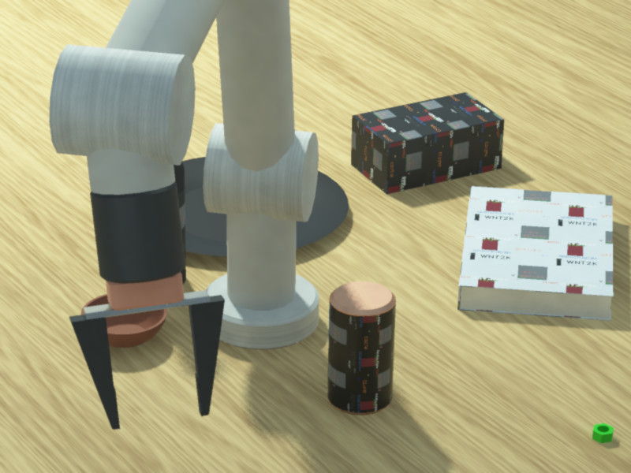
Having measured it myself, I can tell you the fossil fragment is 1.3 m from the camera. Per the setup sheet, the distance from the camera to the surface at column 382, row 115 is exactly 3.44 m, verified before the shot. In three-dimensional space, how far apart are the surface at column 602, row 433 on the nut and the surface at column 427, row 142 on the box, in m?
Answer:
0.76
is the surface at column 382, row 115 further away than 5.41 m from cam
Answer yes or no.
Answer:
No
